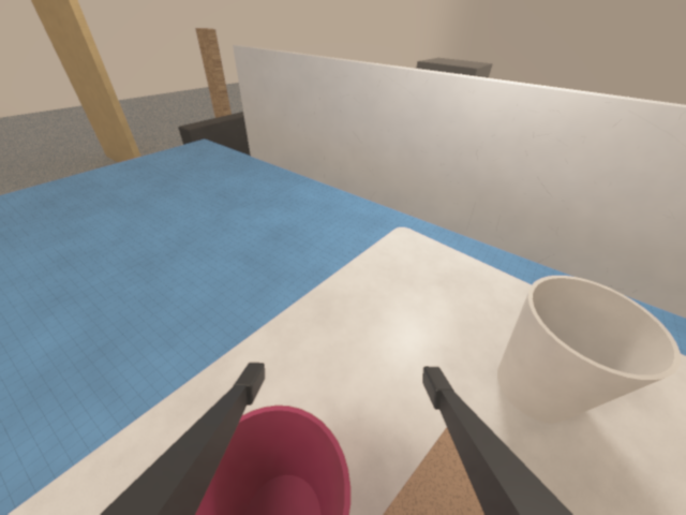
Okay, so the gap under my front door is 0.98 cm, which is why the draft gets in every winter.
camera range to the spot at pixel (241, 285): 35.9 cm
